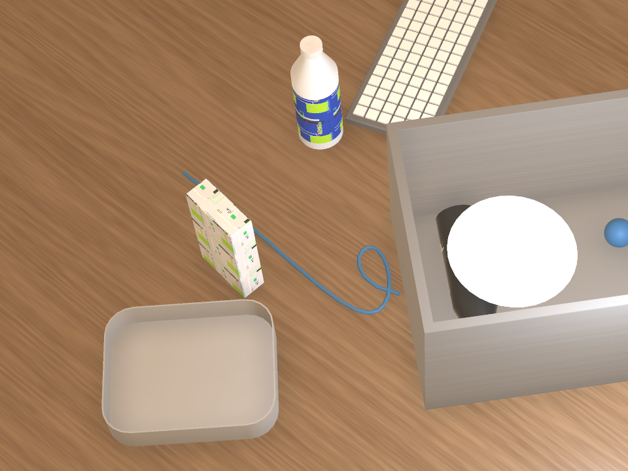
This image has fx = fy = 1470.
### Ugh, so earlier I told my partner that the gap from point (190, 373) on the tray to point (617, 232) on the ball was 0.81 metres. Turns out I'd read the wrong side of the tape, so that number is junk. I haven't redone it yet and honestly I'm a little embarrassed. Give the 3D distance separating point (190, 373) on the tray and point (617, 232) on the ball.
They're about 0.6 metres apart.

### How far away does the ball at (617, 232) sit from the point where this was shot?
Approximately 1.96 metres.

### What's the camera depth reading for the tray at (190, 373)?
It's roughly 1.94 metres from the lens.

